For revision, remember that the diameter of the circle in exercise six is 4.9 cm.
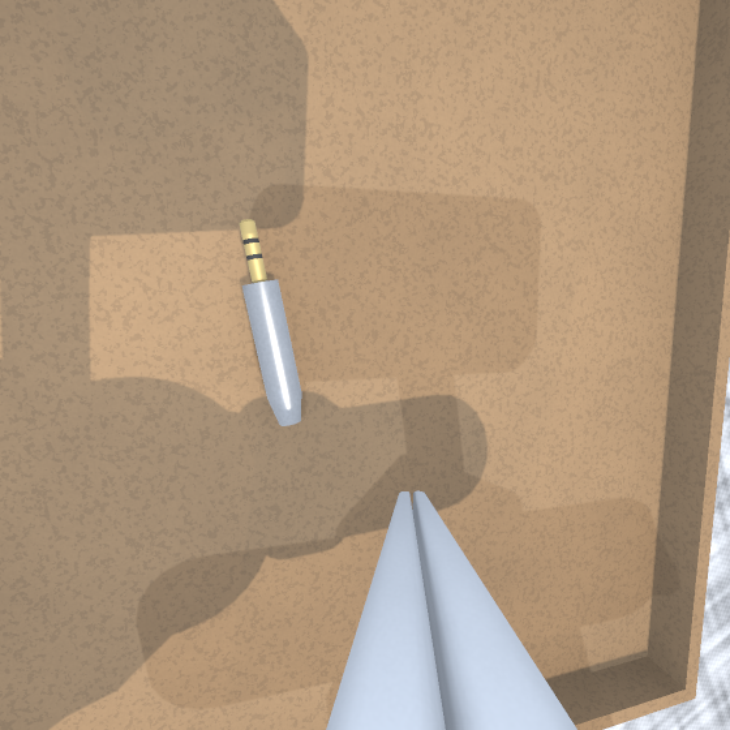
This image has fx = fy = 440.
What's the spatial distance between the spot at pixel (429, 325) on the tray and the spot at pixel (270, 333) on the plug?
Approximately 4.3 cm
